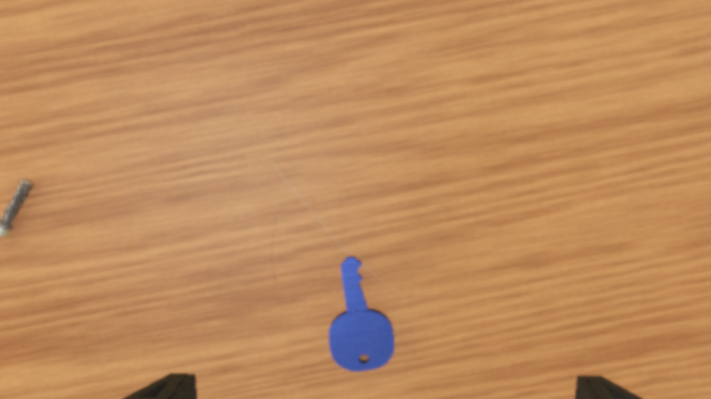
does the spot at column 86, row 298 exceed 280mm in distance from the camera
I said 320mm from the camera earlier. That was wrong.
no
